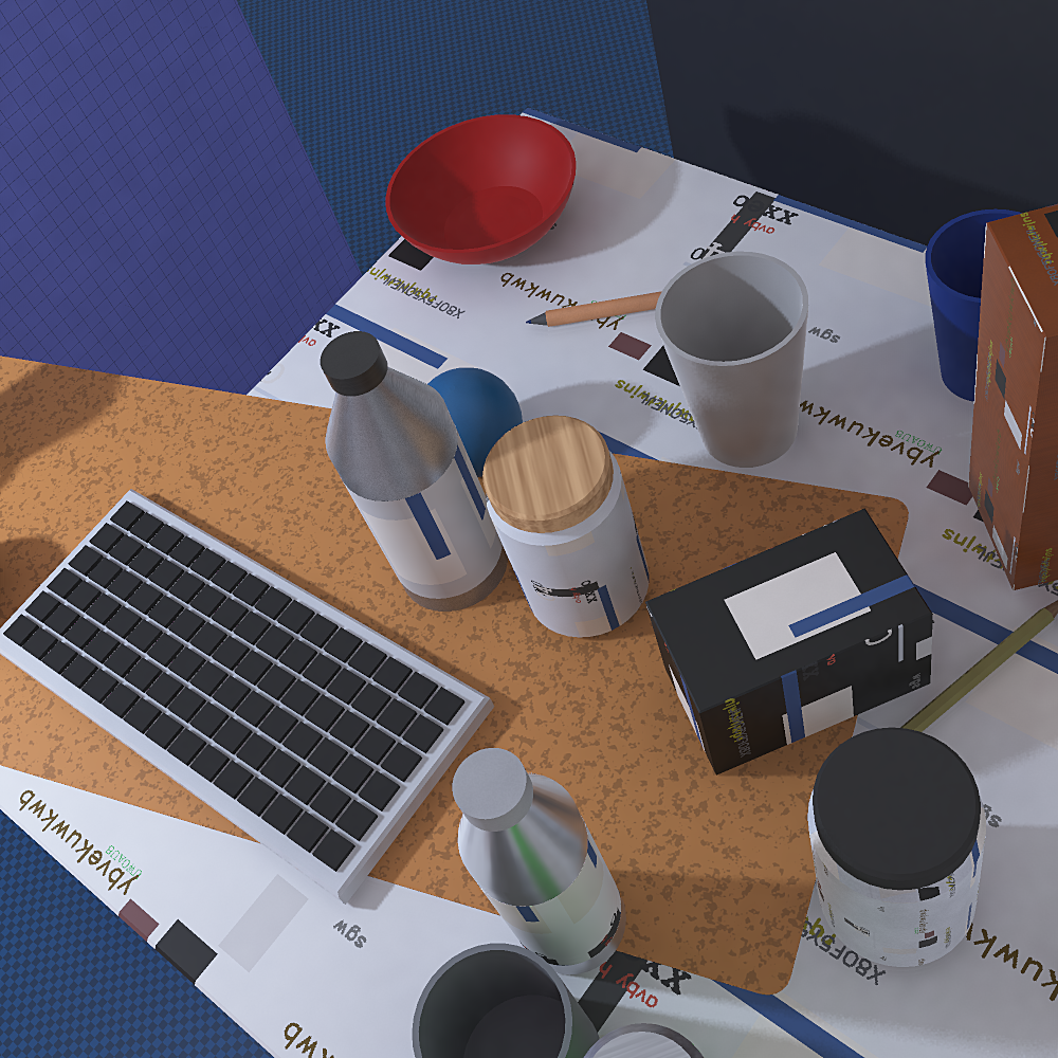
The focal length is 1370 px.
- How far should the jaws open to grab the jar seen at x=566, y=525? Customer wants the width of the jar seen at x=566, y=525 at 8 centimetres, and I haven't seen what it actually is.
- My estimate is 6.8 centimetres.
